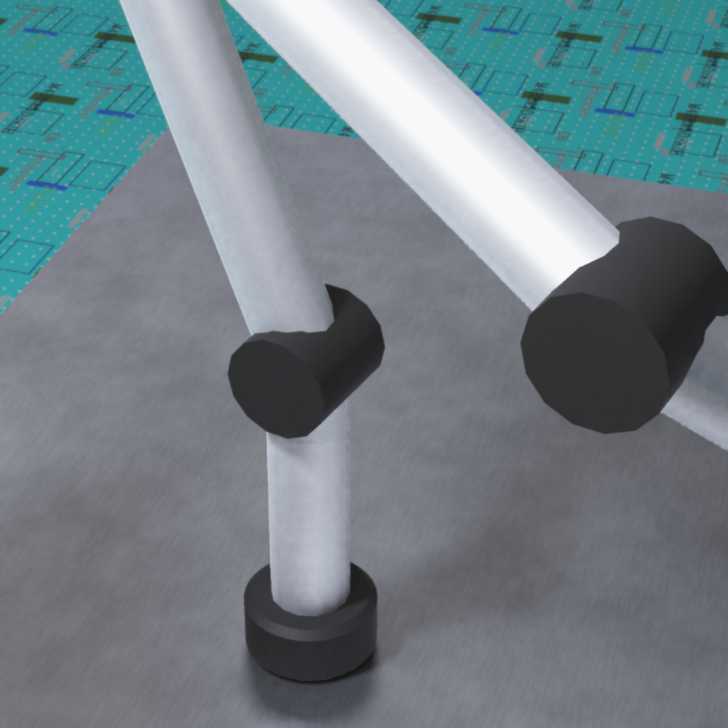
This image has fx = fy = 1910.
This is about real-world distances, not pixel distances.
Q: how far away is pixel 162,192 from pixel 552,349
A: 83.5 centimeters
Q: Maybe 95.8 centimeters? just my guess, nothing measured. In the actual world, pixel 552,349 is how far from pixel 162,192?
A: 83.5 centimeters
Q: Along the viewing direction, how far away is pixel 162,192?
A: 143.5 centimeters
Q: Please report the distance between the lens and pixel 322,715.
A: 97.3 centimeters
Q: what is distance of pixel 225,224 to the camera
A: 87.6 centimeters
